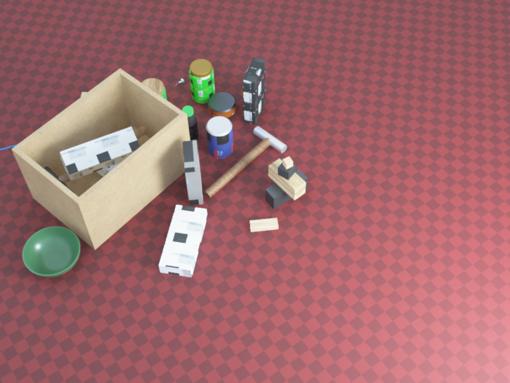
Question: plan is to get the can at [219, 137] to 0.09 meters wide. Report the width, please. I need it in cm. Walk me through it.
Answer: Distance from the camera ≈ 208.3 cm
Edges: (207, 138), (232, 136)
Apparent span = sqrt((232 - 207)^2 + (138 - 136)^2) = 25 px
Focal length ≈ 740 px
Real span = distance from the camera * apparent span / focal length = 208.3 * 25 / 740 = 7.0 cm
